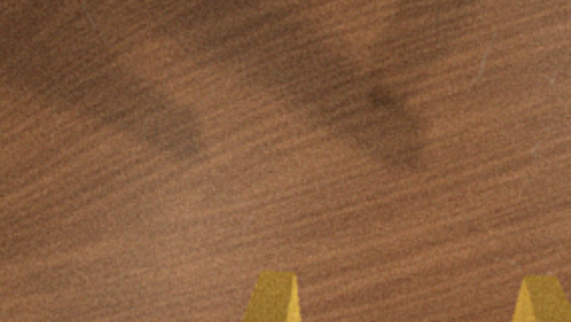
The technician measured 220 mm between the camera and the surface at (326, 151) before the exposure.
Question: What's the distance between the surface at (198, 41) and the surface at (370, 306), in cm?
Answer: 15.8

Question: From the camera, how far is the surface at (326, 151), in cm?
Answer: 22

